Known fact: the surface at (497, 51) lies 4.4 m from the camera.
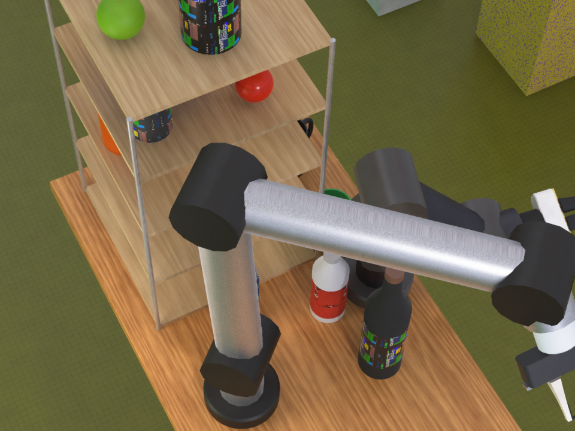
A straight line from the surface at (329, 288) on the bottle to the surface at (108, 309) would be 1.47 m long.
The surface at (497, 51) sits 4.4 m from the camera.
